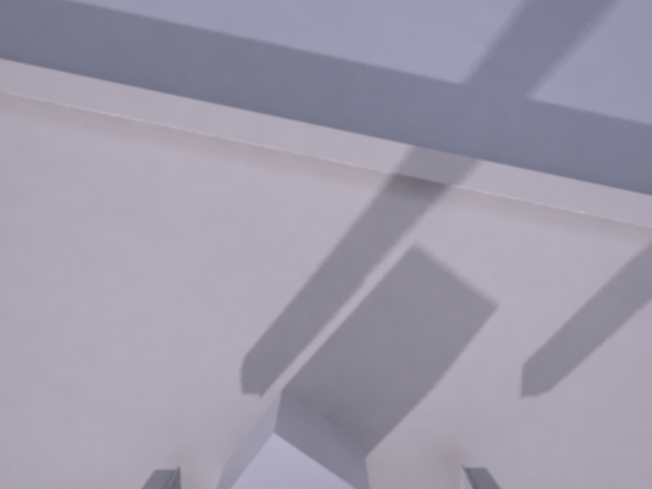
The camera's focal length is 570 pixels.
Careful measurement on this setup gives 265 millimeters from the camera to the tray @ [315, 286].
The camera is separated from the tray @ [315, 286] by 265 millimeters.
